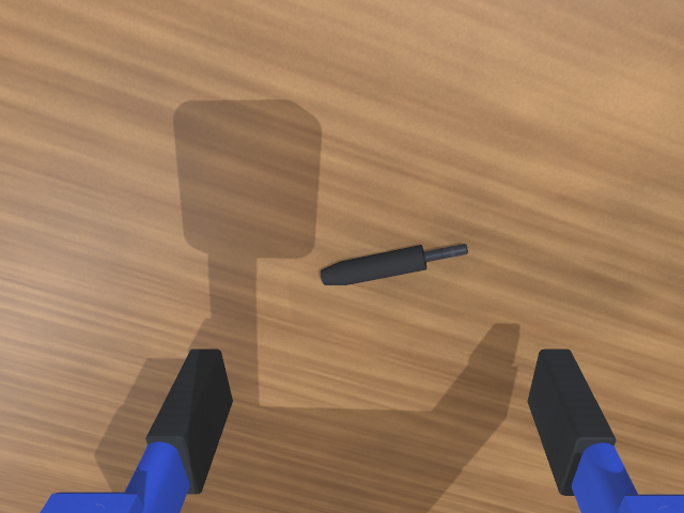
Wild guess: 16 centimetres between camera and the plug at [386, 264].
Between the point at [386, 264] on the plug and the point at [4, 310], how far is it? 15.2 centimetres or so.
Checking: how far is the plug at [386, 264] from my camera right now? Roughly 14.6 centimetres.
